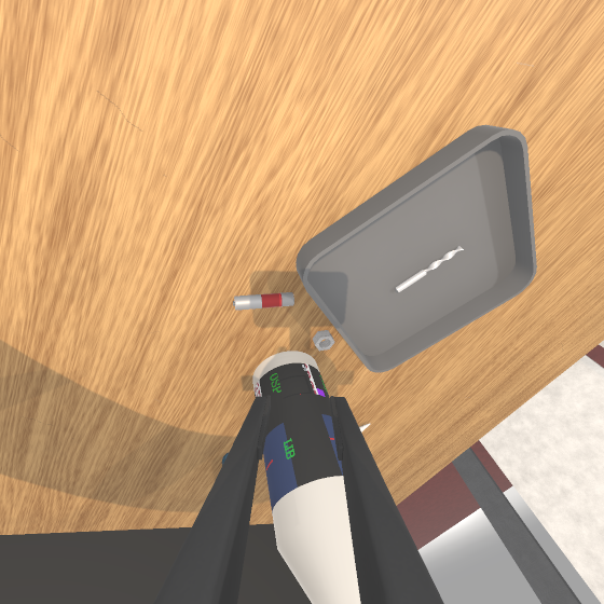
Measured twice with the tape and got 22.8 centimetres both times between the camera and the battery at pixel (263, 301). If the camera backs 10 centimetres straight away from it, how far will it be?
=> 32.8 centimetres
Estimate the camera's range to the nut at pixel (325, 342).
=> about 27.9 centimetres
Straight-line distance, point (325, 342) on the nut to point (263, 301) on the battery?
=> about 8 centimetres
